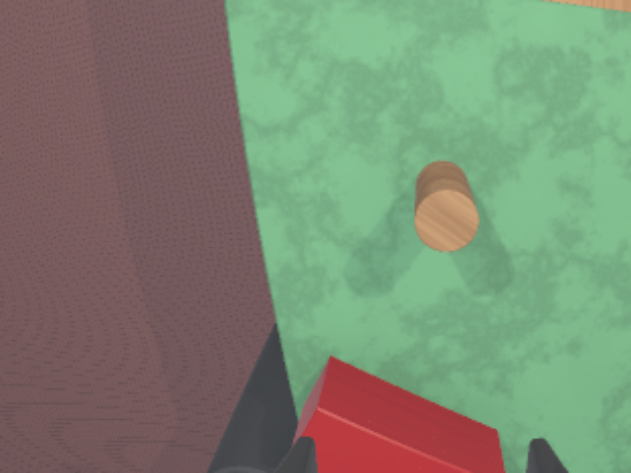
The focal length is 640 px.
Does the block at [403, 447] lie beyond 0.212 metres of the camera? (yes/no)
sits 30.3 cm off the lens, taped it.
yes
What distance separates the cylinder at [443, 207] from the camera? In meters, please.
0.255
